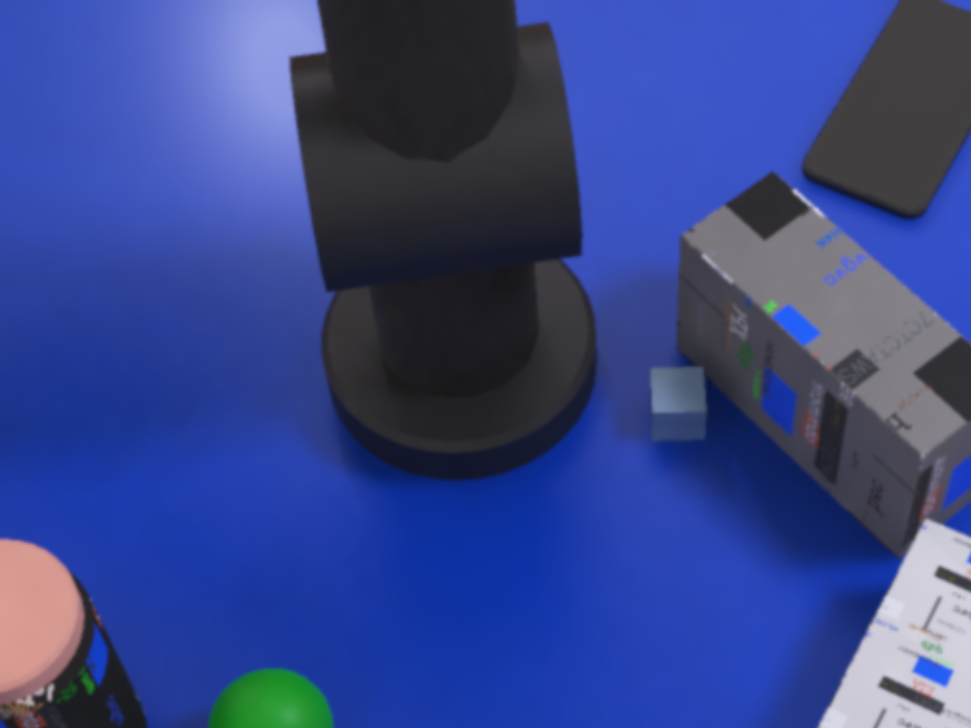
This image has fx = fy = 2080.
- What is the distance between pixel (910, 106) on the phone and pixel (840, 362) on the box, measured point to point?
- 25.7 centimetres
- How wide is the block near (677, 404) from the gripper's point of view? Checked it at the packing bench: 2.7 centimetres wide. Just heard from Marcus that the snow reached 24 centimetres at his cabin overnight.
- 2.7 centimetres
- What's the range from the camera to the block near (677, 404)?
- 105 centimetres
